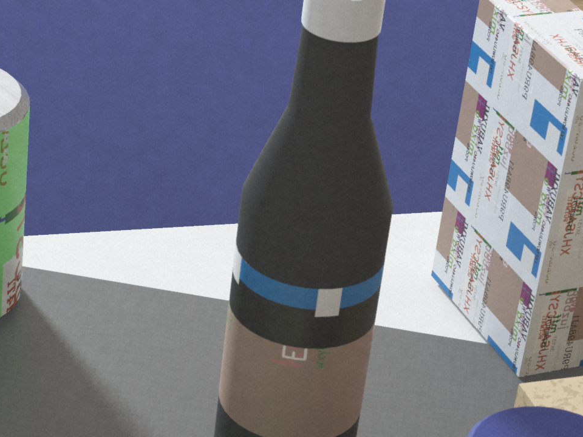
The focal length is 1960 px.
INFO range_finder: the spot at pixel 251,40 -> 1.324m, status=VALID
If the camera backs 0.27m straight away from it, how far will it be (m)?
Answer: 1.594m
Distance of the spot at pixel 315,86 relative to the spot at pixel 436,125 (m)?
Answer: 0.682m
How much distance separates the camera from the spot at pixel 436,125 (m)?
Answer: 1.405m
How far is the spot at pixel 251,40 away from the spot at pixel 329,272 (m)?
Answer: 0.589m
